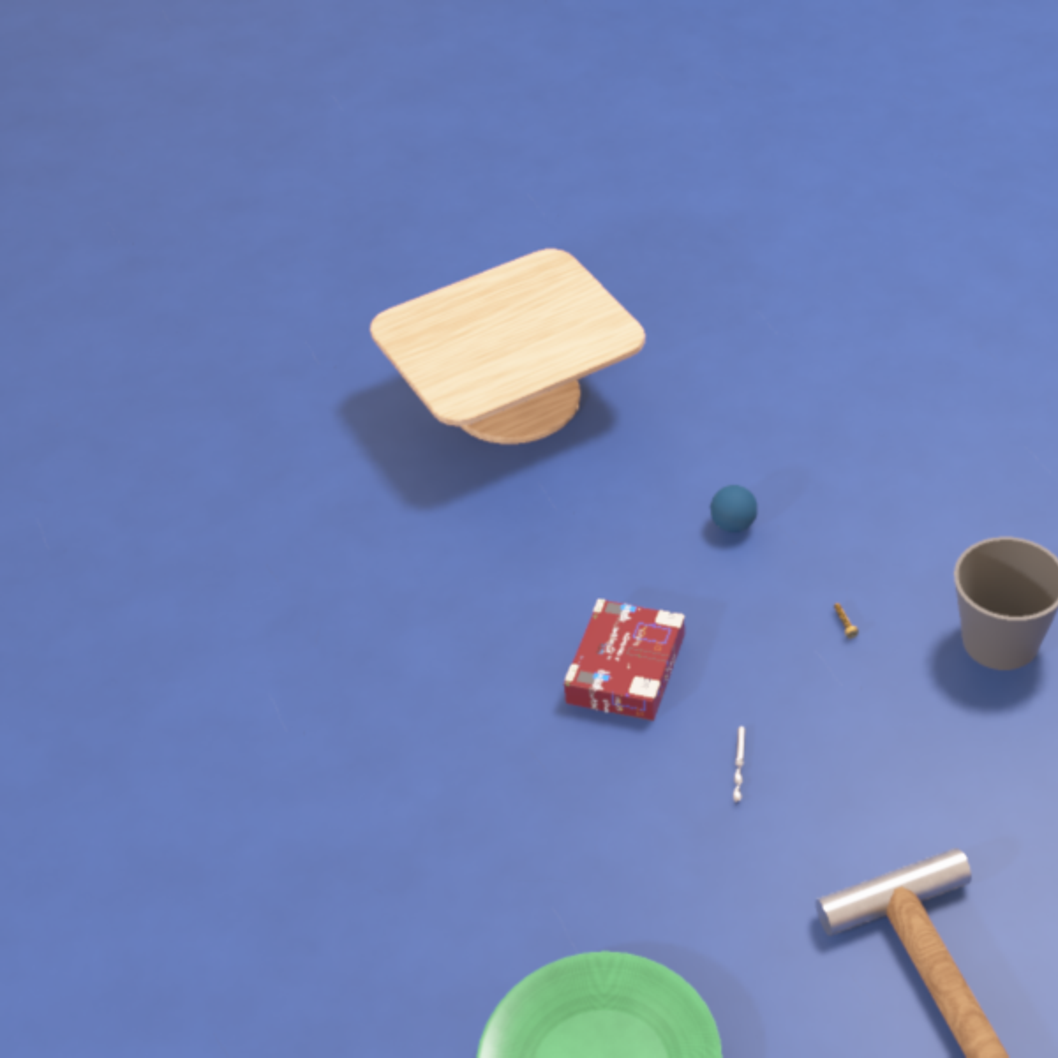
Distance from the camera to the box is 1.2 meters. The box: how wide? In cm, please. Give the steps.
Depth = 120.0 cm, as given
Opposite edges: (580, 643), (668, 674)
Size in pixels = √((668 - 580)² + (674 - 643)²) = 93 px
Focal length ≈ 1780 px
True size = depth × size in pixels / focal length = 120.0 × 93 / 1780 = 6.3 cm
